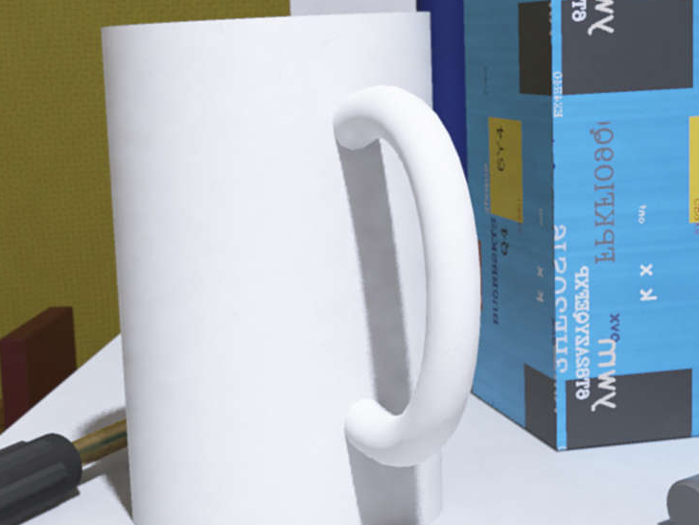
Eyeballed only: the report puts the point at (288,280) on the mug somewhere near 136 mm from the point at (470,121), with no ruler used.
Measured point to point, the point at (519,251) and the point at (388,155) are 96 mm apart.
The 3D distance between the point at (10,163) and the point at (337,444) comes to 2876 mm.
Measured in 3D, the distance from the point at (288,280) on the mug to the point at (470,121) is 138 mm.
